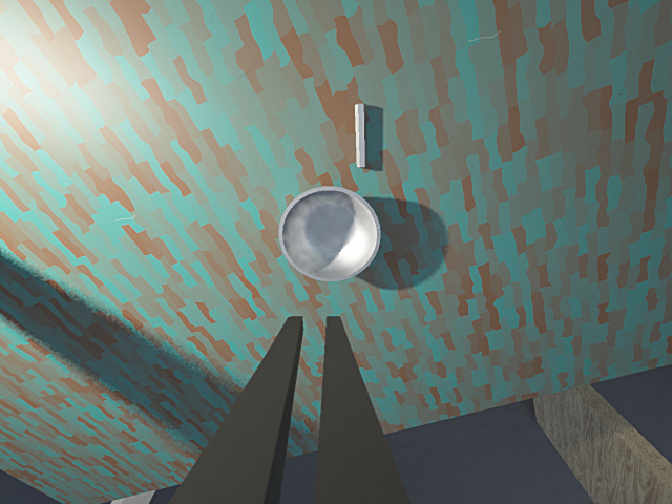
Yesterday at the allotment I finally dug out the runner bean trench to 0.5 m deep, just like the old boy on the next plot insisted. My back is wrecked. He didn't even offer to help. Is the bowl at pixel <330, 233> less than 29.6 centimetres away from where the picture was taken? Yes.
